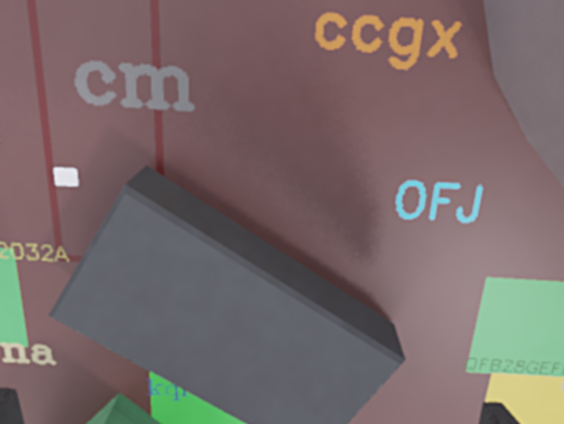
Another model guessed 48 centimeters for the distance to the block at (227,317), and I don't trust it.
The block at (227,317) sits 14 centimeters from the camera.
